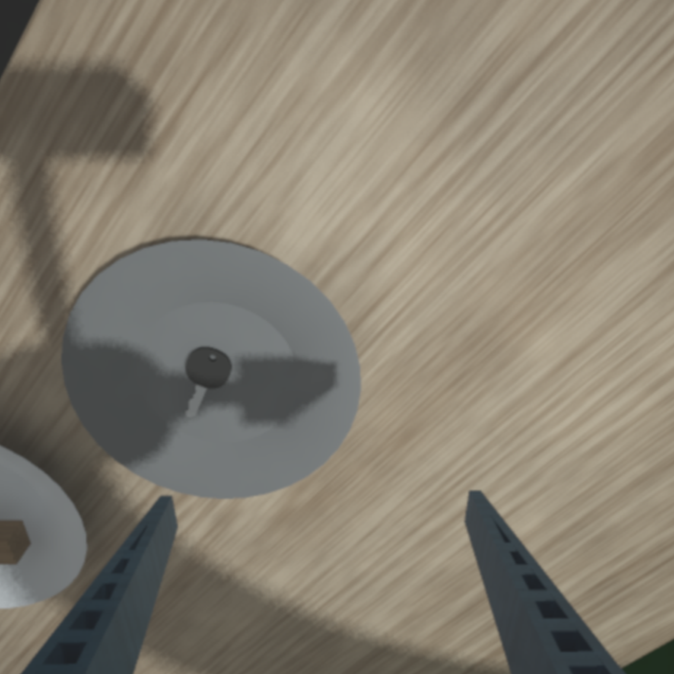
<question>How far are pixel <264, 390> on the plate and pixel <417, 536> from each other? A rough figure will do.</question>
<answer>I'd say 16 centimeters.</answer>
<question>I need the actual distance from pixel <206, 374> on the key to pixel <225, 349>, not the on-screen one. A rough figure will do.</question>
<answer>2 centimeters</answer>
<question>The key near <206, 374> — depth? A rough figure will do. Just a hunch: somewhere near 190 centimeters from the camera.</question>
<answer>Maybe 26 centimeters.</answer>
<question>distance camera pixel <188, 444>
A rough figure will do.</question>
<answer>Its depth is about 28 centimeters.</answer>
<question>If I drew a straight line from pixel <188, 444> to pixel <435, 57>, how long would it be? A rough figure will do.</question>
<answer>Around 24 centimeters.</answer>
